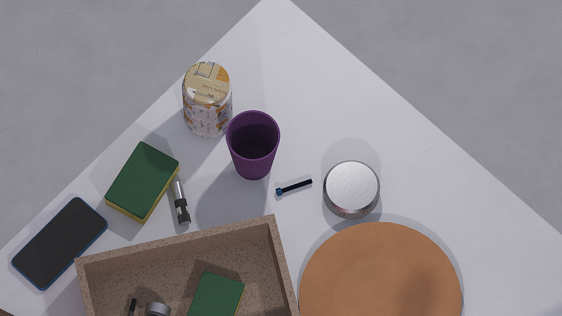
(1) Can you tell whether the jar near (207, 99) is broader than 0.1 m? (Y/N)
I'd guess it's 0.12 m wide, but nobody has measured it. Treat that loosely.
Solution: N
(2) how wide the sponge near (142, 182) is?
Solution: 0.07 m
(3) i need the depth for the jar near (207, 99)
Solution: 3.73 m
